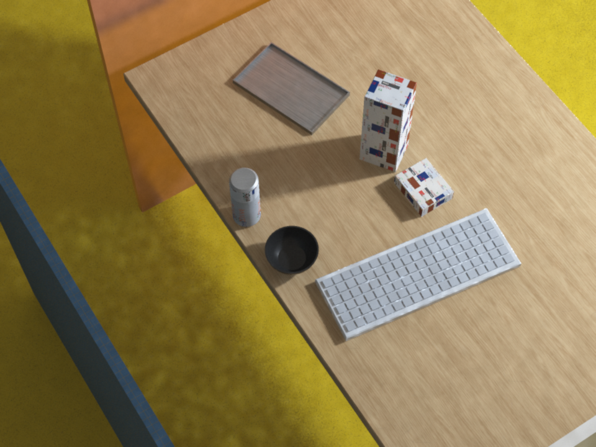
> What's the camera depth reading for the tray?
7.7 ft
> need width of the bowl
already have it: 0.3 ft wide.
0.3 ft
